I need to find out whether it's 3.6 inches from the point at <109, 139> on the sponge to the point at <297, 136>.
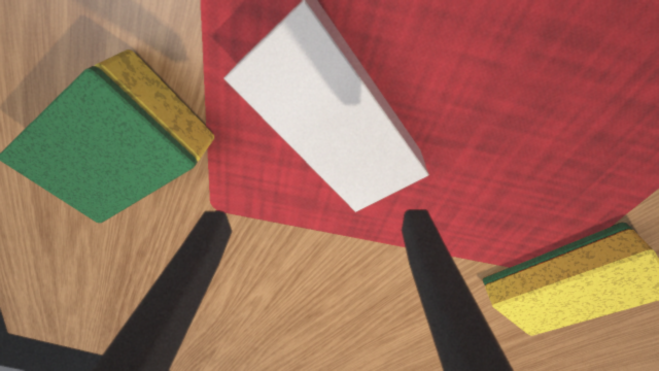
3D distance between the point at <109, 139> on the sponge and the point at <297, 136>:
3.8 inches
